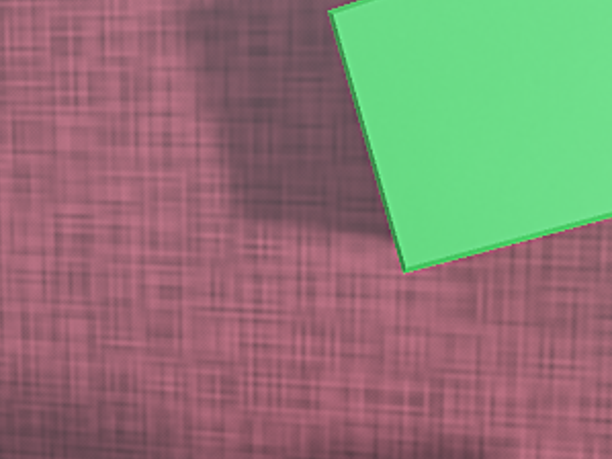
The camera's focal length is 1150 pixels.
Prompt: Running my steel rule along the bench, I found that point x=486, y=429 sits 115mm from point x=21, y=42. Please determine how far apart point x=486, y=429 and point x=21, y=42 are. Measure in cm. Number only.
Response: 11.5

